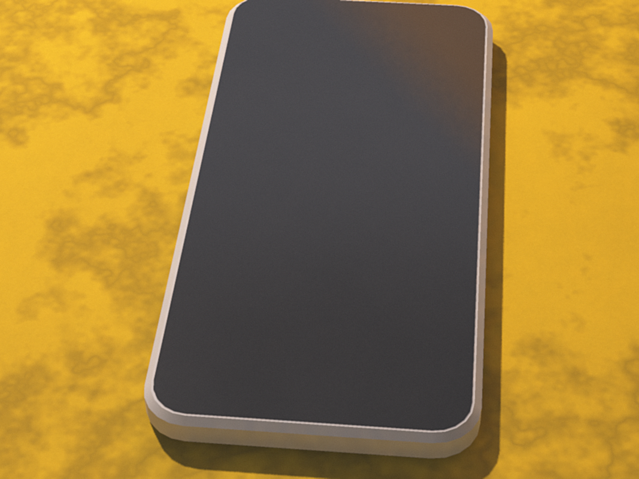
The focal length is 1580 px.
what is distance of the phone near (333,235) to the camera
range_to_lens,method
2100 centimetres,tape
Roughly 35 centimetres. The 2100 centimetres figure must have the wrong number or unit.
